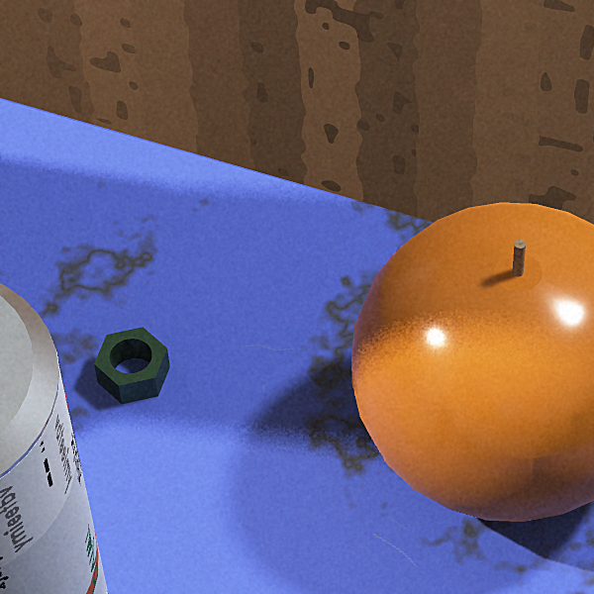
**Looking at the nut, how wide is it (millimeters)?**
18 millimetres

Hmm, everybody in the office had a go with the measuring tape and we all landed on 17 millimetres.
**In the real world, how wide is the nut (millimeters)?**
17 millimetres

